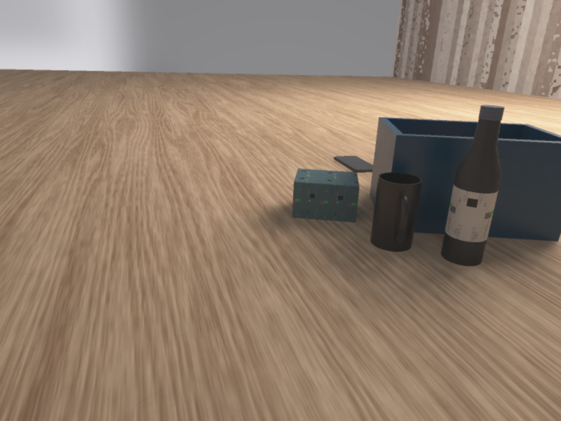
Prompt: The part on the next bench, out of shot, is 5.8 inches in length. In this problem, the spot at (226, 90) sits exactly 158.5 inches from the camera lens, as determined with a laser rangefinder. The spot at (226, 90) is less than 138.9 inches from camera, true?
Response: Nope.

